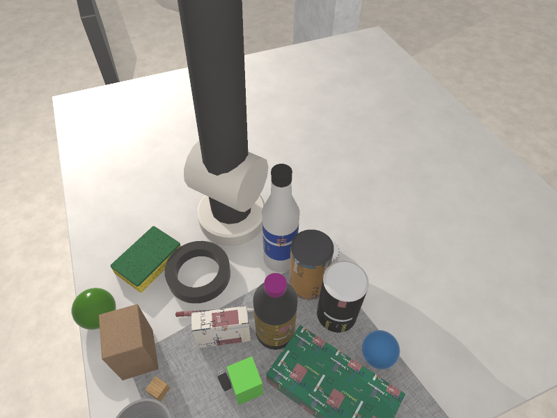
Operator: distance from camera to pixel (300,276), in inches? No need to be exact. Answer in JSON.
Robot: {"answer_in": 26}
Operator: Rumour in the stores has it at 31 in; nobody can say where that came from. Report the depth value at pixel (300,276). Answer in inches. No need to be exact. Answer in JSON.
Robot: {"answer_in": 26}
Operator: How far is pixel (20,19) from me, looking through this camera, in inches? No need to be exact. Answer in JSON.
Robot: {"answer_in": 106}
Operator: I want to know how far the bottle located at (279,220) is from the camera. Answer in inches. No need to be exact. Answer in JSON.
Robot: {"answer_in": 25}
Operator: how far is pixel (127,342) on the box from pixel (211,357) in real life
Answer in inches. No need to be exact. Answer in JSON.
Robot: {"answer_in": 6}
